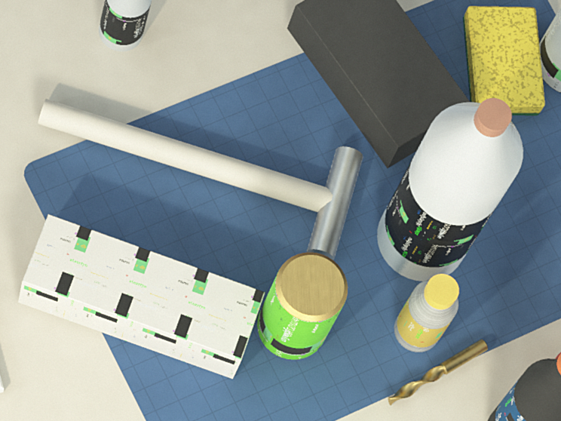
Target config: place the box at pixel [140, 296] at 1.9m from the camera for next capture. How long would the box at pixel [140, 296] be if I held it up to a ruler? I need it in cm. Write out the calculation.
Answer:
Distance ≈ 248.7 cm
Endpoints: (32, 257), (249, 335)
Span in pixels = √((249 − 32)² + (335 − 257)²) = 231 px
Focal length ≈ 2730 px
Real span = distance × span in pixels ÷ focal length = 248.7 × 231 ÷ 2730 = 21.0 cm
